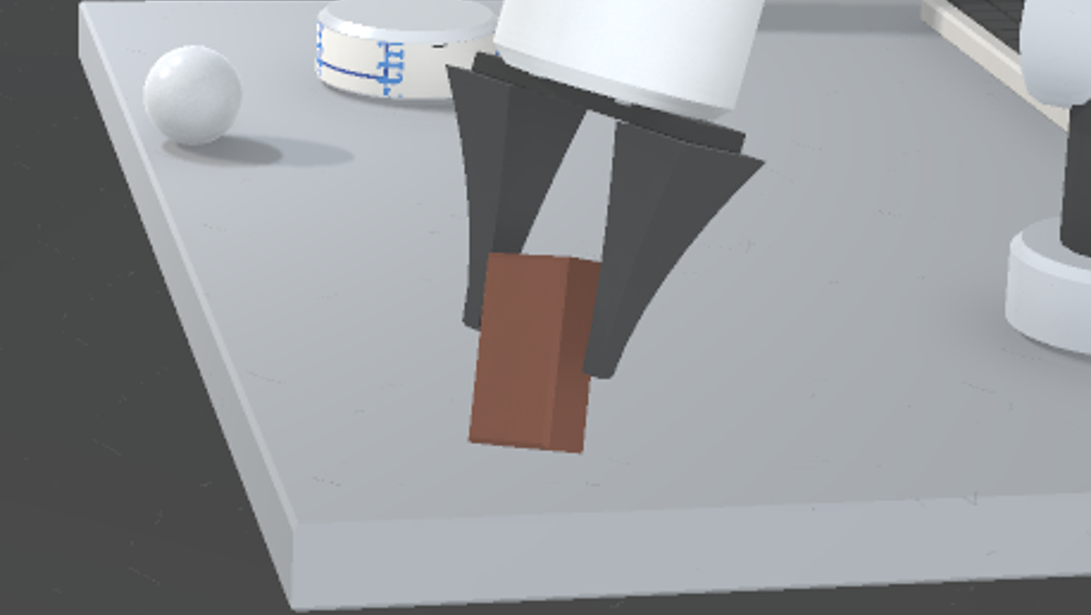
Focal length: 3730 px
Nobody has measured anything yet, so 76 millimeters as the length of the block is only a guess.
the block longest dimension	52 millimeters.
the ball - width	42 millimeters.
